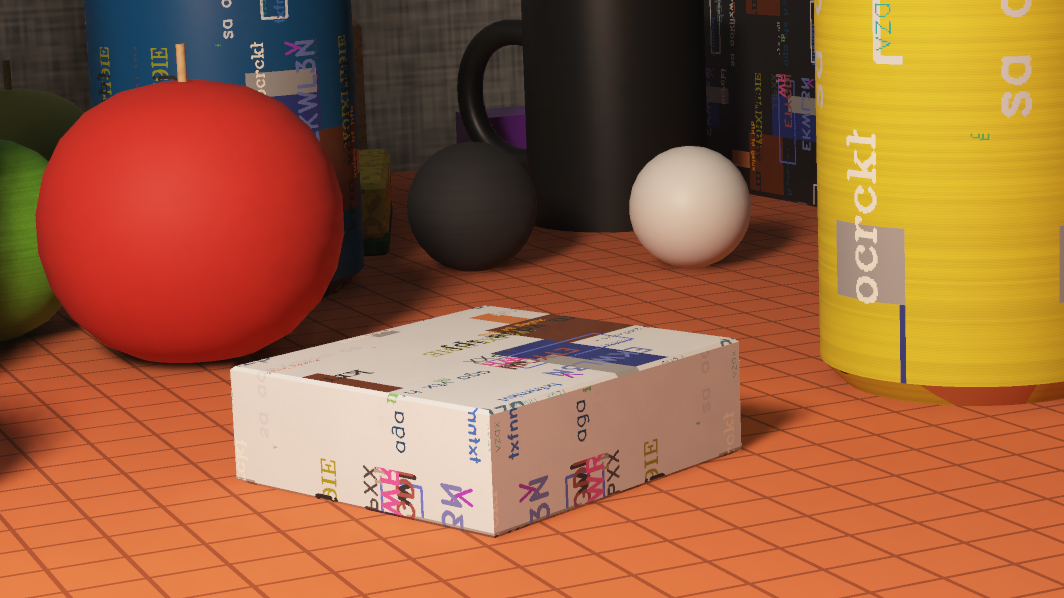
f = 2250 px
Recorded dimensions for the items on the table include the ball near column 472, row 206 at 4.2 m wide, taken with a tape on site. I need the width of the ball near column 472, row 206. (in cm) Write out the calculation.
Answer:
4.2 m can't be right, so I'll go by the picture.
Distance from the camera ~ 73.0 cm
Edges: (407, 207), (536, 207)
Span in pixels = 536 - 407 = 129 px
Physical span = distance from the camera * span in pixels / focal length = 73.0 * 129 / 2250 = 4.2 cm
